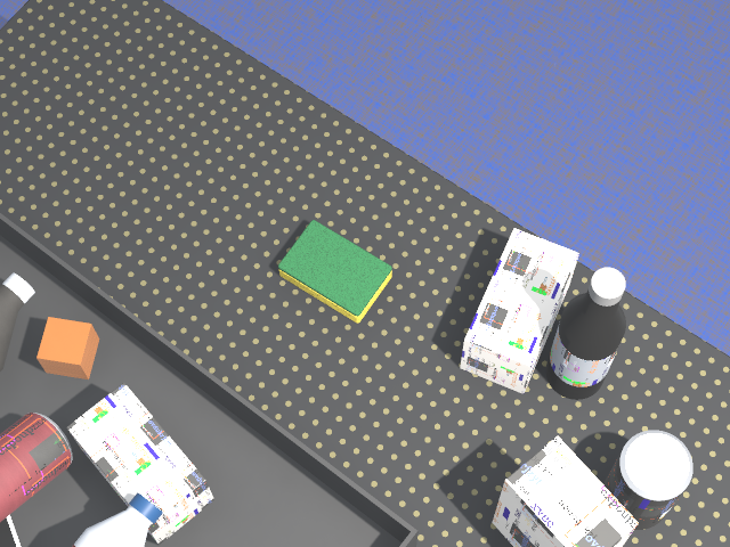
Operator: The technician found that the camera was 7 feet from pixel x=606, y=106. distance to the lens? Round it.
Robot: 7 feet
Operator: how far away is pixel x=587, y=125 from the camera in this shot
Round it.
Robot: around 7 feet
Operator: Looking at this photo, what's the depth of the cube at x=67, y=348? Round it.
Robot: around 4 feet
